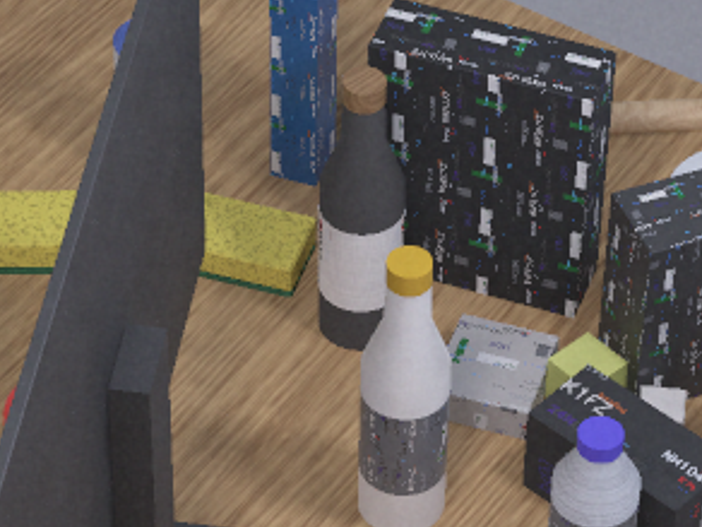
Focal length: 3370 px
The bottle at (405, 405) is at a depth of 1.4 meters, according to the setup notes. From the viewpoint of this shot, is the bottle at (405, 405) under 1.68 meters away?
yep
